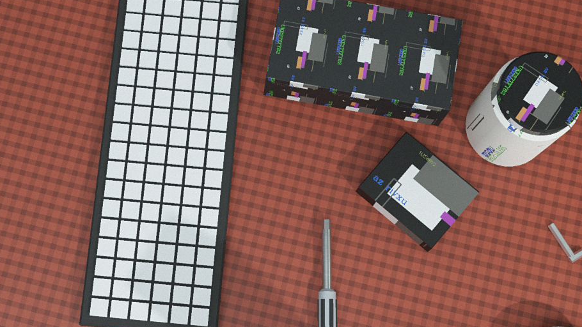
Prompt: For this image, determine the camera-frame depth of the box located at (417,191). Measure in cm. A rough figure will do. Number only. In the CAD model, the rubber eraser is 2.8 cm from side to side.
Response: 107

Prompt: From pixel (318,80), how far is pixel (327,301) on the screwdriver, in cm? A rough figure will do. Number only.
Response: 21

